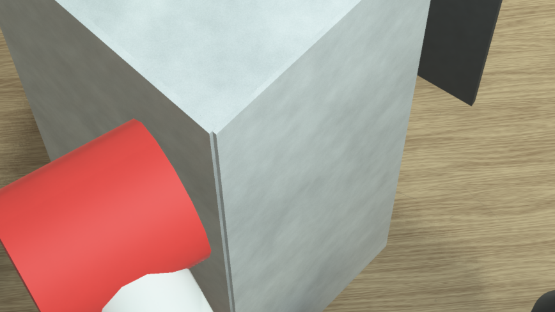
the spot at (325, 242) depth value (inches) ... 51.2
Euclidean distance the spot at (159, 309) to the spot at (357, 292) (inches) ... 32.3
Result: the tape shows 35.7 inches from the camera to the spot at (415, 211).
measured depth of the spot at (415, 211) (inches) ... 35.7
